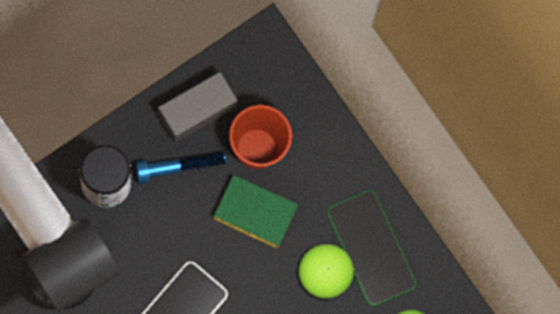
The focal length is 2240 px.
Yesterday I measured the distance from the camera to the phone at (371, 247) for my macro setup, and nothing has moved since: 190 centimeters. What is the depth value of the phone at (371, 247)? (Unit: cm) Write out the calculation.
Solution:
Depth = 190.0 cm, as given
Answer: 190.0 cm
